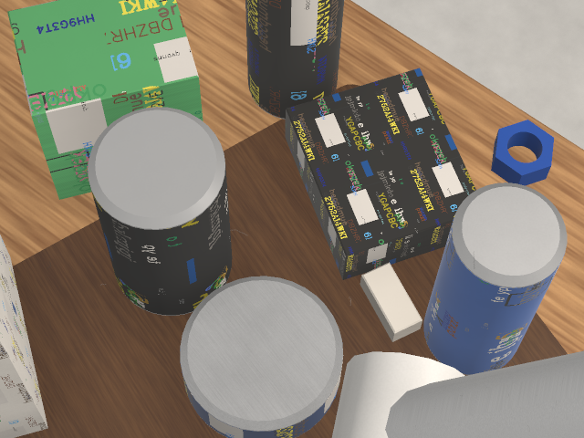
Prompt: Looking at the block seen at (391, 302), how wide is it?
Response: Around 1.9 centimeters.

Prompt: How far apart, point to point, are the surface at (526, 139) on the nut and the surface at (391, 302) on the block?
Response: Around 13.4 centimeters.

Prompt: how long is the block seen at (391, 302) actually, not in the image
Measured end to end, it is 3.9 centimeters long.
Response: 3.9 centimeters.

